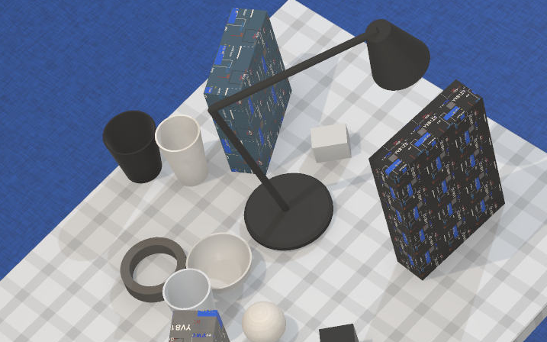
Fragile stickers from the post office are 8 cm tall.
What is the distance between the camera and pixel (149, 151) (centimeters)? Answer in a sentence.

That's 402 cm.

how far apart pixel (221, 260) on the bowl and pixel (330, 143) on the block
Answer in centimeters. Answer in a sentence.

It's about 25 cm.

